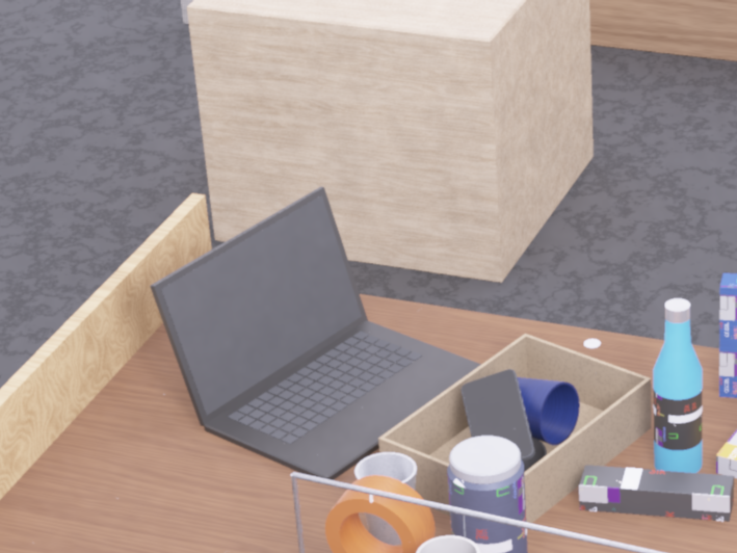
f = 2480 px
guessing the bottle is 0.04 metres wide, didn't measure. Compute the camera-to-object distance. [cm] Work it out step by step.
Physical span ~ 5.8 cm
Opposite edges: (654, 385), (702, 385)
Span in the image = 702 - 654 = 48 px
Distance from the camera = focal length * physical span / span in the image = 2480 * 5.8 / 48 = 299.7 cm
